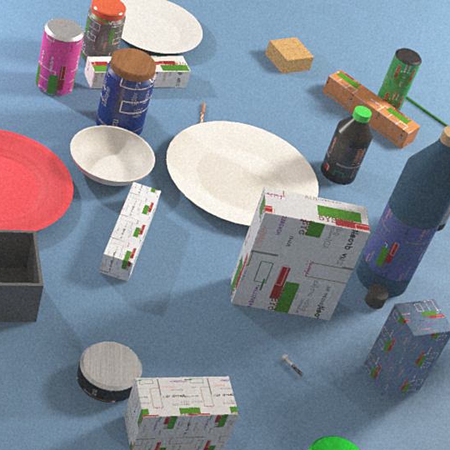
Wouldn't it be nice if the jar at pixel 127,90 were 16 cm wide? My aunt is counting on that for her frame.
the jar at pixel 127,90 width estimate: 8 cm
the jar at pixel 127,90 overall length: 13 cm
